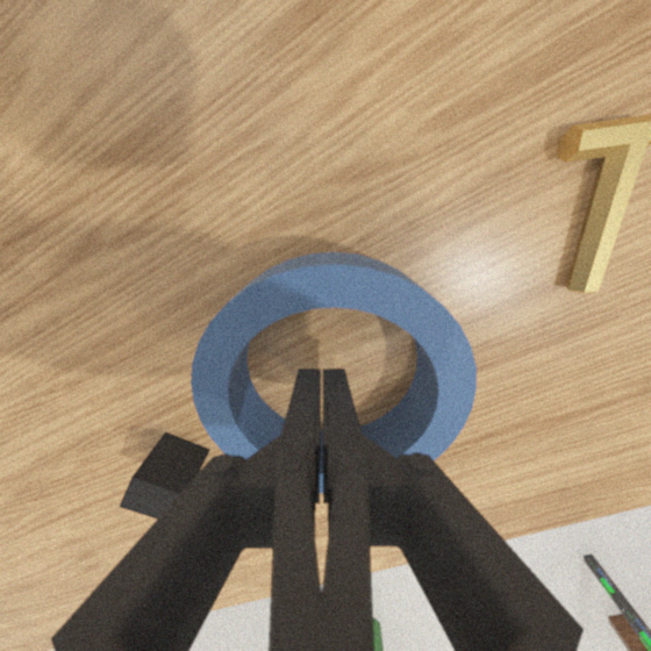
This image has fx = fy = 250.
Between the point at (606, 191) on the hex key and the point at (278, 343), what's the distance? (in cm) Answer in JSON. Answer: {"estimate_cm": 12.3}
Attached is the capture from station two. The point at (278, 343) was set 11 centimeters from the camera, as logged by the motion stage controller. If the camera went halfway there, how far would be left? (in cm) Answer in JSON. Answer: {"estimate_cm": 5.5}
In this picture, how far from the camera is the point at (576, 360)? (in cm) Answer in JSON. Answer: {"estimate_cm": 11.2}
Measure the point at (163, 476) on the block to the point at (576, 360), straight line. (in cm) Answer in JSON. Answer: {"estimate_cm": 19.3}
